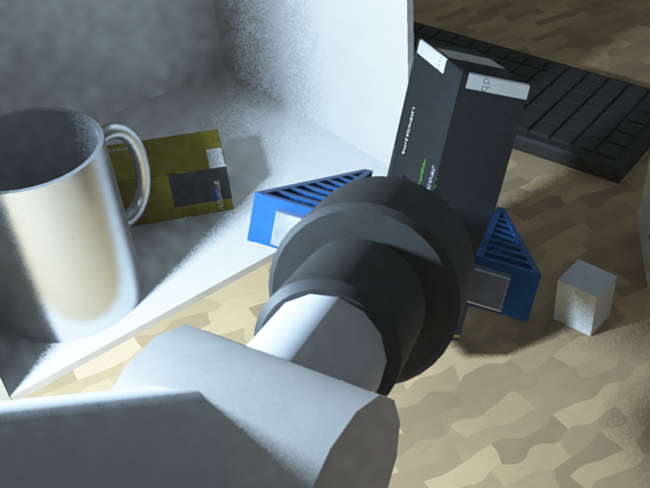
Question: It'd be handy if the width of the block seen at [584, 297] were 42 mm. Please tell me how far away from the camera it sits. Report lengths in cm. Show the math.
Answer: Real span ≈ 3.8 cm
Edge pixels: (557, 285), (610, 309)
Span in pixels = √((610 − 557)² + (309 − 285)²) = 58 px
Focal length ≈ 910 px
Distance = focal length × real span ÷ span in pixels = 910 × 3.8 ÷ 58 = 59.6 cm
